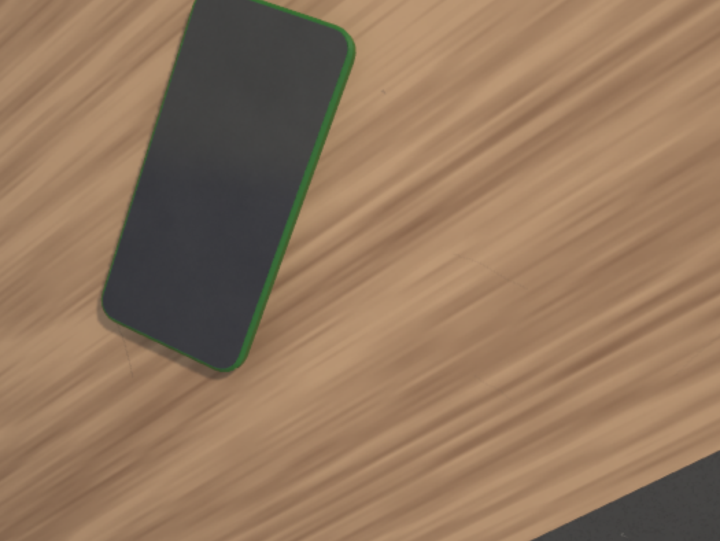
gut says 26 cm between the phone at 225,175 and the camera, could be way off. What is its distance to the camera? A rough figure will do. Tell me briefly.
Roughly 31 cm from the viewpoint.

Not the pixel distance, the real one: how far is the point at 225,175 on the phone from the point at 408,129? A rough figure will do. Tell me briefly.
I get 8 cm.

